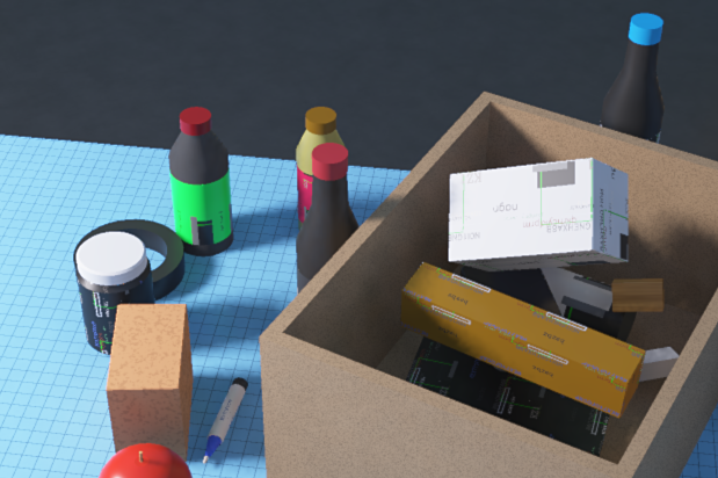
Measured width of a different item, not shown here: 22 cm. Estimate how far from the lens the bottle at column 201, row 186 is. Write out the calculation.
True size ≈ 5.6 cm
Edge pixels: (170, 184), (228, 179)
Apparent size = √((228 - 170)² + (184 - 179)²) = 58 px
Focal length ≈ 1410 px
Depth = focal length × true size / apparent size = 1410 × 5.6 / 58 = 136.1 cm
